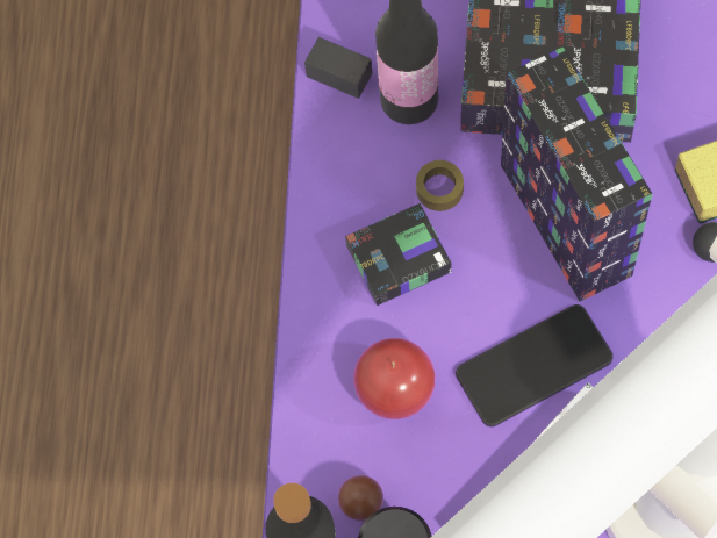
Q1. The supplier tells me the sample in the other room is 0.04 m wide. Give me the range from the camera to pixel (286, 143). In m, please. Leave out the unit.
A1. 2.99

